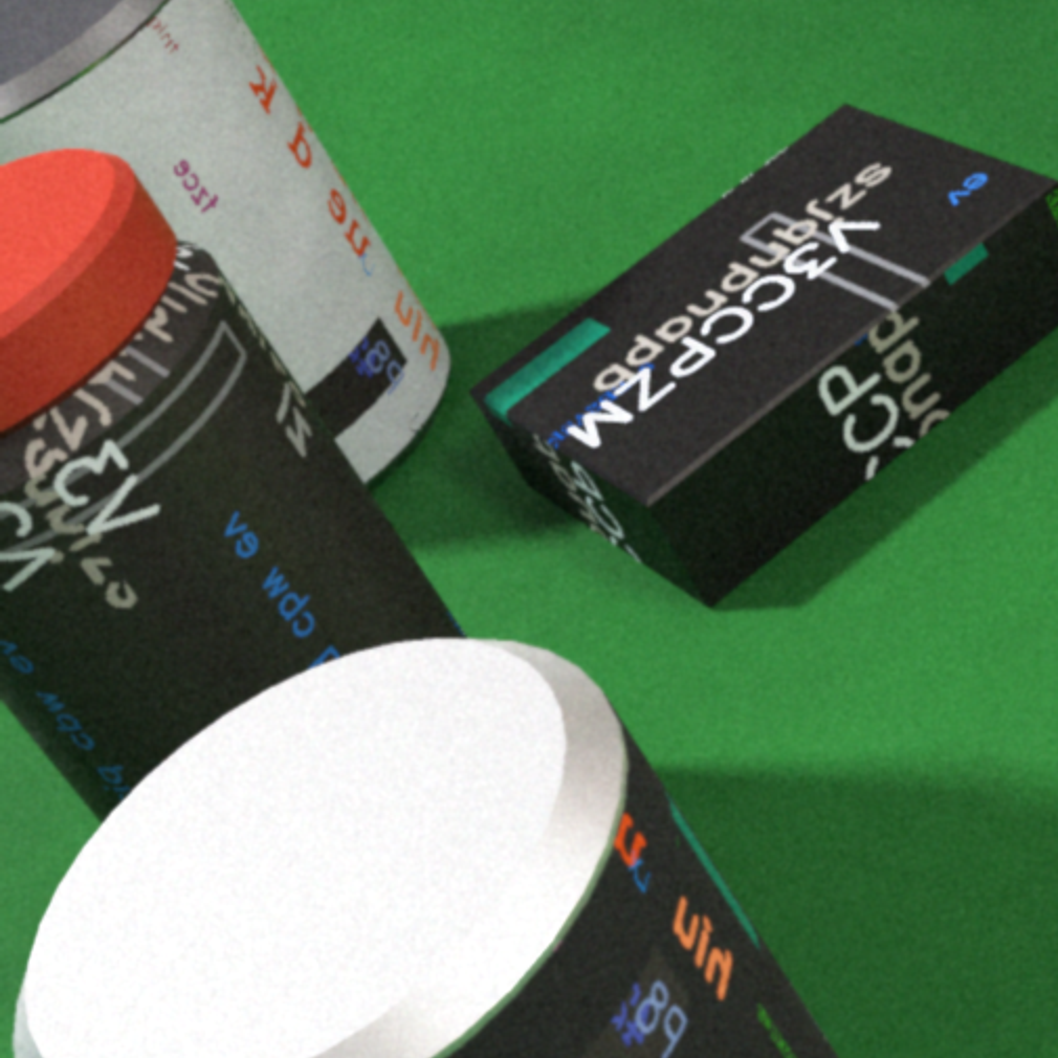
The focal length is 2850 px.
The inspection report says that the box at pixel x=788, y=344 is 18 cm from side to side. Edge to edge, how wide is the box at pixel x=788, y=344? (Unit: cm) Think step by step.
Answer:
True size ≈ 18.0 cm (your figure)
No estimate is needed, so the answer is 18.0 cm.
